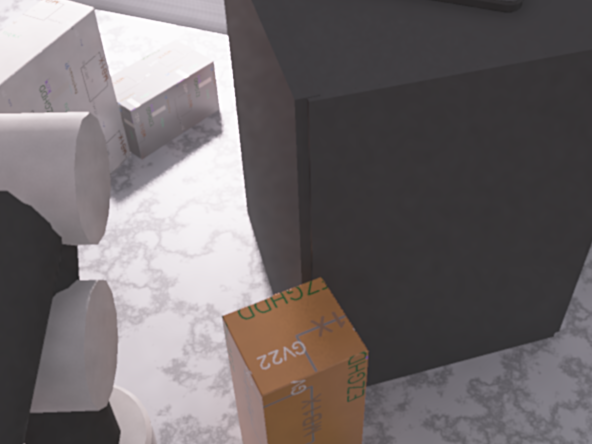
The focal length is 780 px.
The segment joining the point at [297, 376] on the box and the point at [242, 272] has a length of 31.8 cm.
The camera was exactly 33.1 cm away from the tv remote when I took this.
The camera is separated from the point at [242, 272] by 79.8 cm.
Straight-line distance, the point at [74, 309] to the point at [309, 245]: 16 cm.
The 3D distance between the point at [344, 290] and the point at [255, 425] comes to 11.9 cm.
